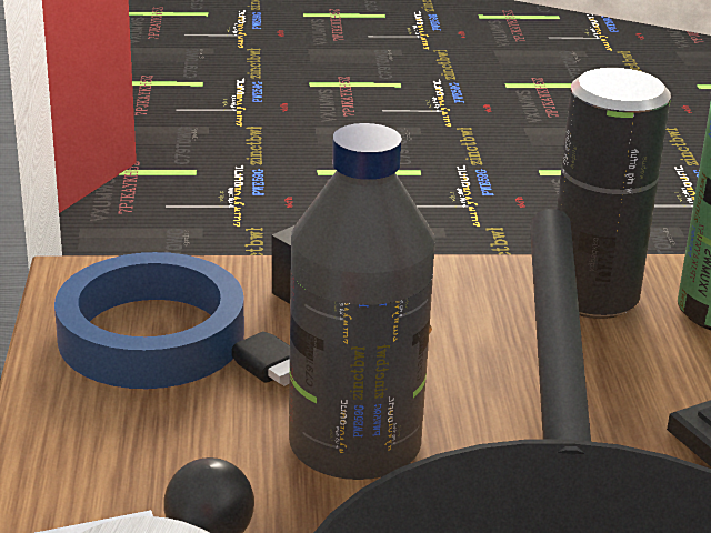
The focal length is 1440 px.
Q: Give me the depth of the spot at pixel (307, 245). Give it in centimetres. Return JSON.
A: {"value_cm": 63.9}
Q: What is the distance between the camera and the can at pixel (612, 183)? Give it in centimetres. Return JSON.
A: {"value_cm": 77}
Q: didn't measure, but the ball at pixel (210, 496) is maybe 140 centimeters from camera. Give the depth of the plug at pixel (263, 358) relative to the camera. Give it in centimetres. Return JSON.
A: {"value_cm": 75.2}
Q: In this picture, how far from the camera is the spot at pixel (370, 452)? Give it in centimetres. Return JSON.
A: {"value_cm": 67.7}
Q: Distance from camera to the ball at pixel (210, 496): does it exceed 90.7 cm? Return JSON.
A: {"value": false}
